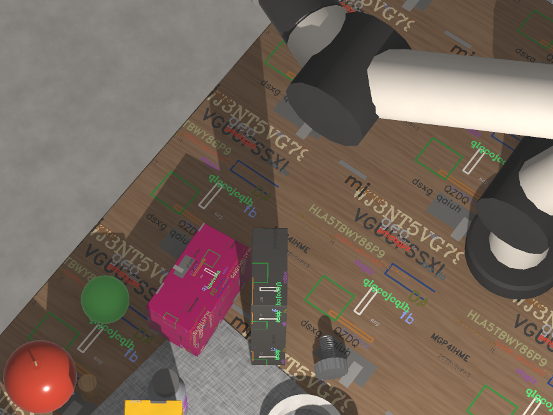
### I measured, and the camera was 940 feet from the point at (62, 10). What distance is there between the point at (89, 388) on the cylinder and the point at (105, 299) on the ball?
approximately 0.3 feet

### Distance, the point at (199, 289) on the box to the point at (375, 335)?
approximately 0.7 feet

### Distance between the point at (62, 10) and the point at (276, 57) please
approximately 3.9 feet

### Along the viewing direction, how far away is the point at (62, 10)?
About 11 feet, going by the photo. Is 940 feet a typo?

